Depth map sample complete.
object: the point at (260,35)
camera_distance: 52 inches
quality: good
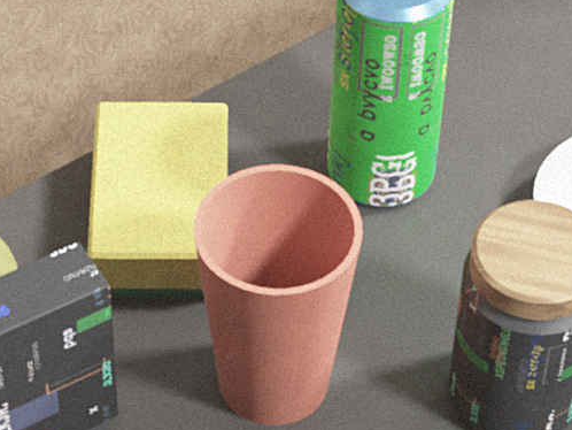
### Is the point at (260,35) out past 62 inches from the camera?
no

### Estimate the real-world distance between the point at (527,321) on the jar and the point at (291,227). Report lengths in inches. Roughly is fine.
4 inches

